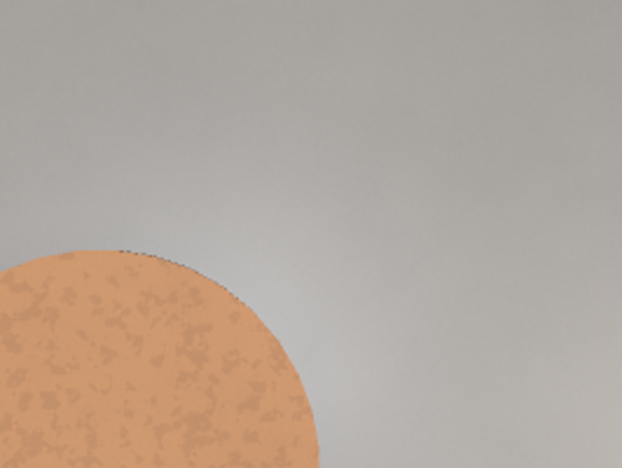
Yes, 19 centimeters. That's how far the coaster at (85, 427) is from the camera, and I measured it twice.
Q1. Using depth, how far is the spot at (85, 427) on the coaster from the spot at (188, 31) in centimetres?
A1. The straight-line distance between the spot at (85, 427) on the coaster and the spot at (188, 31) is 10 centimeters.

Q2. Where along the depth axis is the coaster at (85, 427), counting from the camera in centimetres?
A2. The camera sees the coaster at (85, 427) at a depth of 19 centimeters.

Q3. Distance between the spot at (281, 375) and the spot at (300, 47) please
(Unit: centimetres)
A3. The vector from the spot at (281, 375) to the spot at (300, 47) has a length of 8 centimeters.

